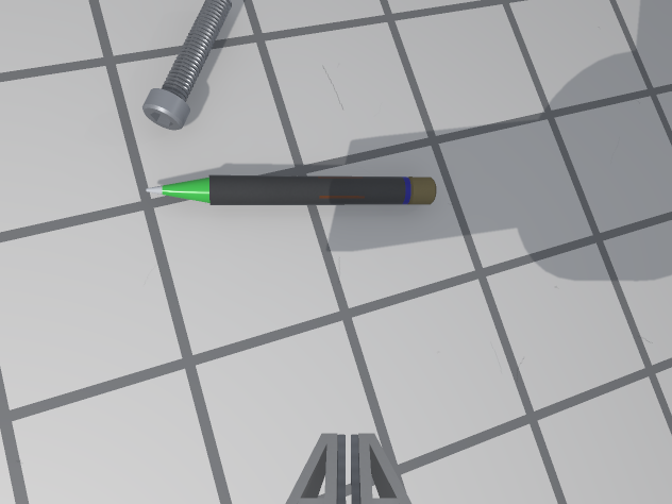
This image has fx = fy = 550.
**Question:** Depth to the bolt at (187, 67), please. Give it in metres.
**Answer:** 0.203

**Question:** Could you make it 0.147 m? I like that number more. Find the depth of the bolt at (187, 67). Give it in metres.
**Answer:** 0.203

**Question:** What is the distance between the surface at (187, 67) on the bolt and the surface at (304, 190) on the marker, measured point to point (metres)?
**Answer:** 0.063

